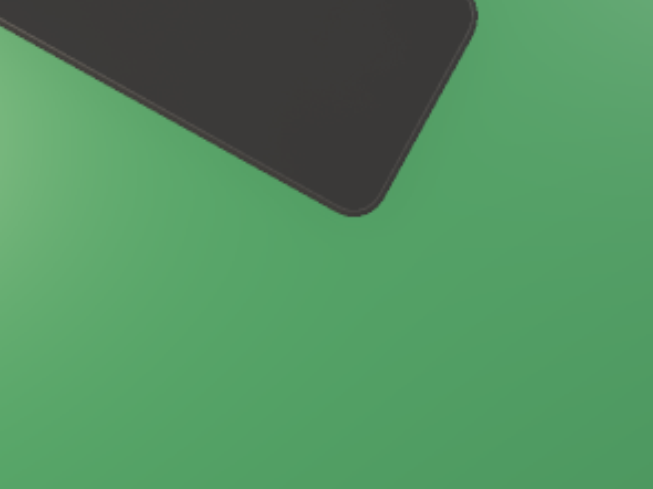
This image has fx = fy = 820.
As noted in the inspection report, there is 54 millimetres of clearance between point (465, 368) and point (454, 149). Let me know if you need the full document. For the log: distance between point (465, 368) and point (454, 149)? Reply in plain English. In the real scene, point (465, 368) and point (454, 149) are separated by 54 millimetres, point to point.
